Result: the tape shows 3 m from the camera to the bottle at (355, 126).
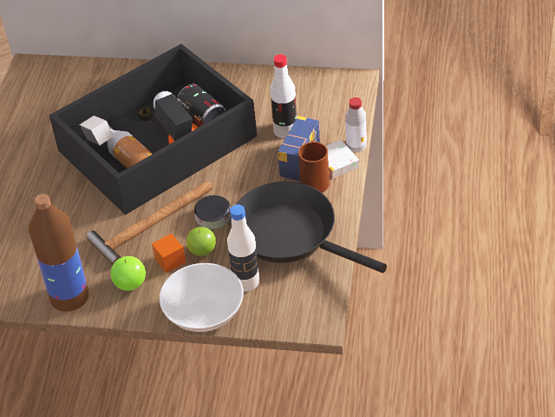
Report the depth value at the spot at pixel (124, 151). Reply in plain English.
The depth is 3.02 m.
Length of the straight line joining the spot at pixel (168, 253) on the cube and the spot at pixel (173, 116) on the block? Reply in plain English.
It comes to 0.37 m.
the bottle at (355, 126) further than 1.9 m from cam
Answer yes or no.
yes
